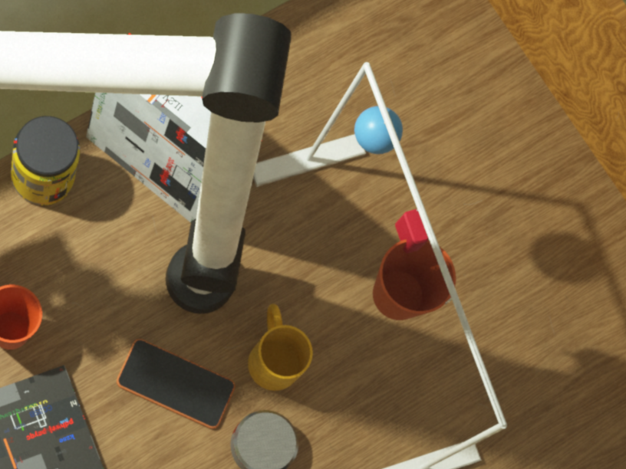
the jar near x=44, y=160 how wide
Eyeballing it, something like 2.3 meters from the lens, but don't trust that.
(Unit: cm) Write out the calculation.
Depth ≈ 215.9 cm
Edges: (12, 154), (77, 167)
Span in pixels = √((77 - 12)² + (167 - 154)²) = 66 px
Focal length ≈ 1700 px
Physical span = depth × span in pixels / focal length = 215.9 × 66 / 1700 = 8.4 cm
